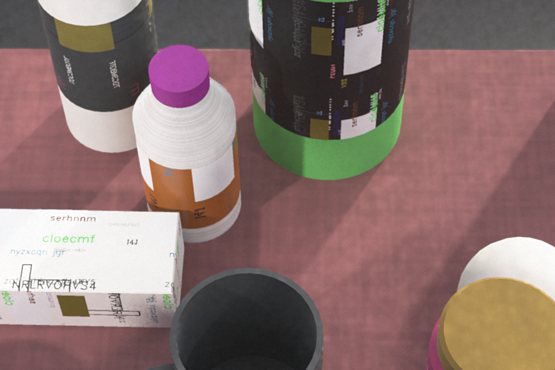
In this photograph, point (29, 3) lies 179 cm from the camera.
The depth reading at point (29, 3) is 179 cm.
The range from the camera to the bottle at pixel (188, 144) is 68 cm.
